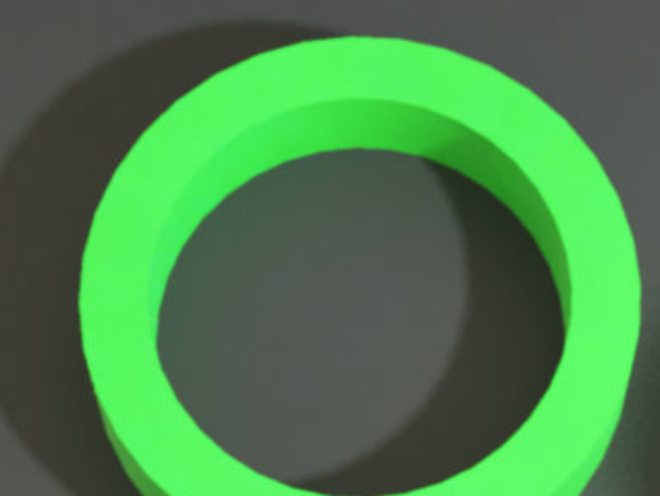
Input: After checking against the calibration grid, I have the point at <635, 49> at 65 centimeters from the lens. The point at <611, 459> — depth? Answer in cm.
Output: about 62.2 centimeters
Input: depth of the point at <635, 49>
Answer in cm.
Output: 65 centimeters
